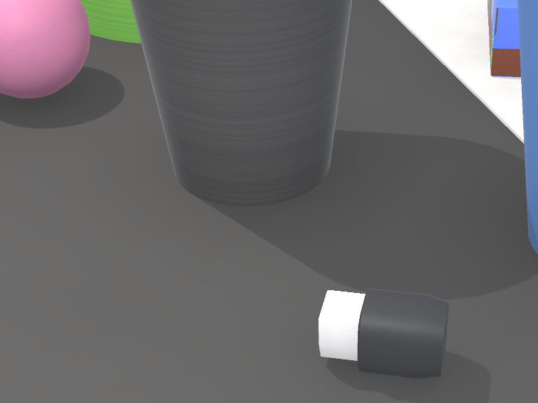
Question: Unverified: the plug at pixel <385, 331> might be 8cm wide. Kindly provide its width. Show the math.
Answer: Distance ≈ 30.3 cm
Endpoints: (377, 373), (386, 290)
Span in pixels = √((386 − 377)² + (373 − 290)²) = 83 px
Focal length ≈ 1120 px
Physical span = distance × span in pixels / focal length = 30.3 × 83 / 1120 = 2.2 cm
